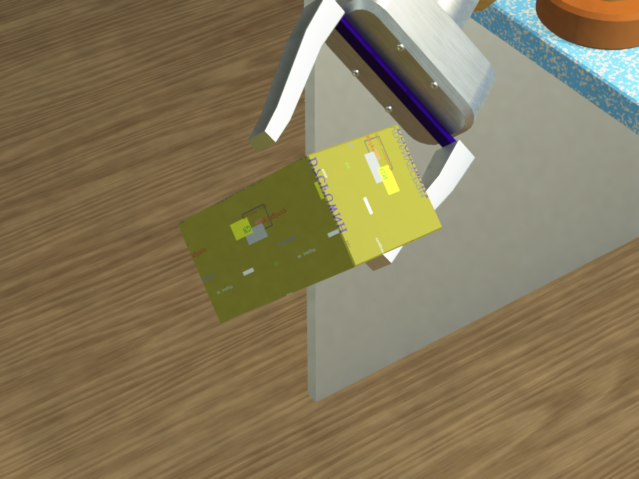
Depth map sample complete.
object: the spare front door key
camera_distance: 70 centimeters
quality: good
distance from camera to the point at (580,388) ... 189 centimeters
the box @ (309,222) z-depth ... 74 centimeters
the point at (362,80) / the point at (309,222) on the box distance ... 19 centimeters
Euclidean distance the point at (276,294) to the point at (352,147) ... 10 centimeters
